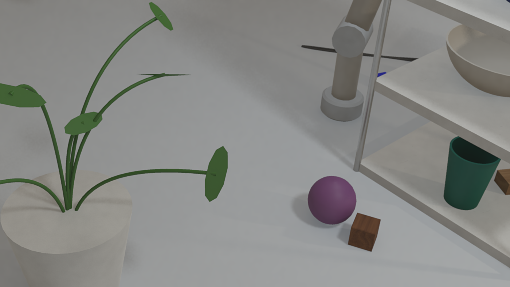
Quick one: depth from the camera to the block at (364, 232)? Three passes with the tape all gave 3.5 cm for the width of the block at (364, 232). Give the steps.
Actual size: about 3.5 cm (from the question)
Edges: (351, 228), (377, 235)
Size in pixels = sqrt((377 - 351)^2 + (235 - 228)^2) = 27 px
Focal length: about 700 px
Depth = focal length * actual size / size in pixels = 700 * 3.5 / 27 = 90.7 cm
